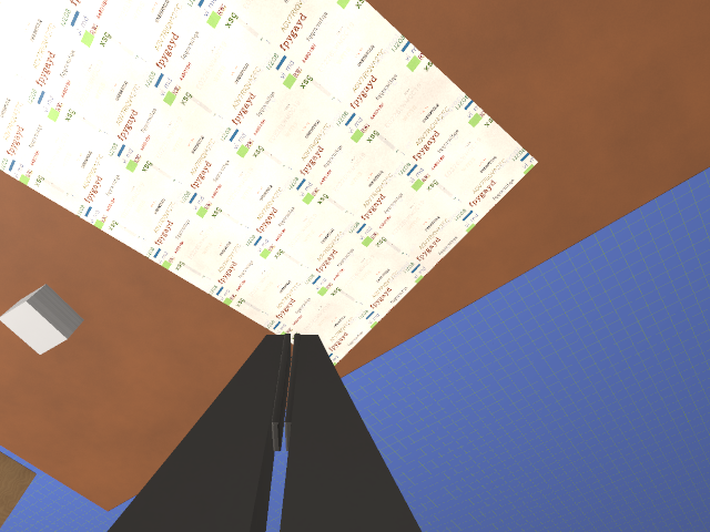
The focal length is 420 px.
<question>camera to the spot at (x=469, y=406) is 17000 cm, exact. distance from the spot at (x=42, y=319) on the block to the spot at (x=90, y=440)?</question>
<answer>15.1 cm.</answer>
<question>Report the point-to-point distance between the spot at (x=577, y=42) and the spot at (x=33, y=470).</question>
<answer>195.5 cm.</answer>
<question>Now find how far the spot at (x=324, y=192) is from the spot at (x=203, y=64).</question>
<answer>10.1 cm.</answer>
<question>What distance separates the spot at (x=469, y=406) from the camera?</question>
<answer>Roughly 141.5 cm. The 17000 cm figure must have the wrong number or unit.</answer>
